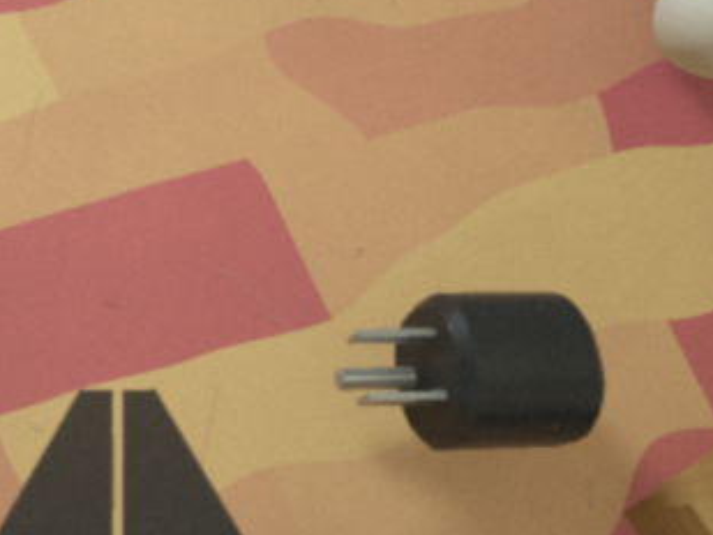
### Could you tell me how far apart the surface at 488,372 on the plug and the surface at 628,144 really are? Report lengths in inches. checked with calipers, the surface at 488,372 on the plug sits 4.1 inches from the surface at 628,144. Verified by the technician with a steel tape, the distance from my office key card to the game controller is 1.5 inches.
4.1 inches

